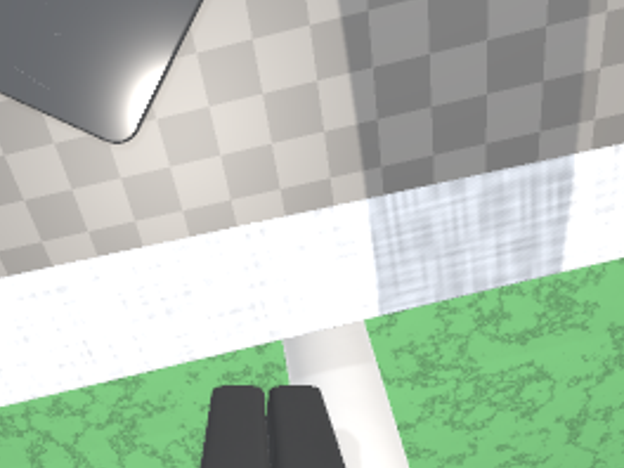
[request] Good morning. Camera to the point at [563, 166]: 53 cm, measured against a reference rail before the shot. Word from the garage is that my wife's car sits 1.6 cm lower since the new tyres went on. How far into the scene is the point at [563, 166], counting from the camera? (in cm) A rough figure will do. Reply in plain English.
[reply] 53 cm.
